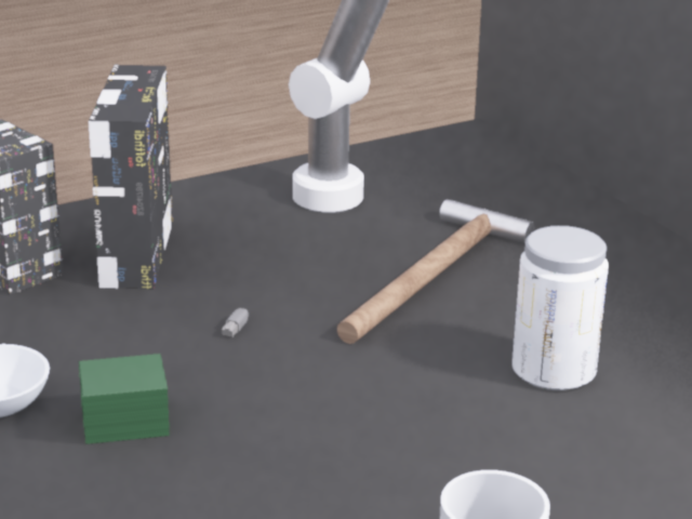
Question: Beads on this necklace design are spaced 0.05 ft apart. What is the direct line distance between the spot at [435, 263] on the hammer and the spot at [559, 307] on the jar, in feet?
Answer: 0.8 ft

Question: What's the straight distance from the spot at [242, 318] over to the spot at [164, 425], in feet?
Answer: 0.7 ft

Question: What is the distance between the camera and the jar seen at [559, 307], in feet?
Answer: 4.6 ft

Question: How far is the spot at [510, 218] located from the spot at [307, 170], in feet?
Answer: 0.9 ft

